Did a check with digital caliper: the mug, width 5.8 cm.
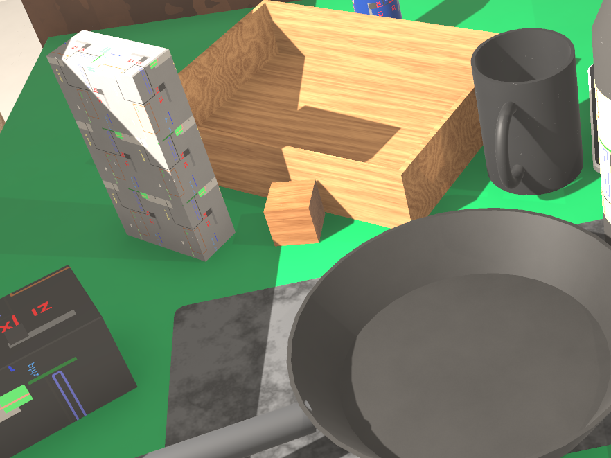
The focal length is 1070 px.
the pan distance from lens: 55.6 cm
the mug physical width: 5.8 cm
